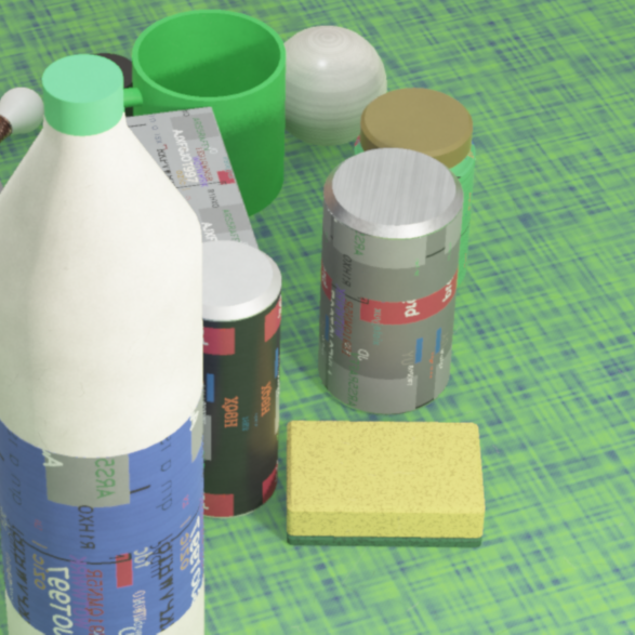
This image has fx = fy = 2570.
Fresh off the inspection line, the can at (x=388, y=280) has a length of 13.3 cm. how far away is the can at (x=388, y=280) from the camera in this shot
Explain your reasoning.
Real size ≈ 13.3 cm (from the question)
Opposite edges: (386, 415), (394, 149)
Apparent size = √((394 − 386)² + (415 − 149)²) = 266 px
Distance = focal length × real size ÷ apparent size = 2570 × 13.3 ÷ 266 = 128.5 cm
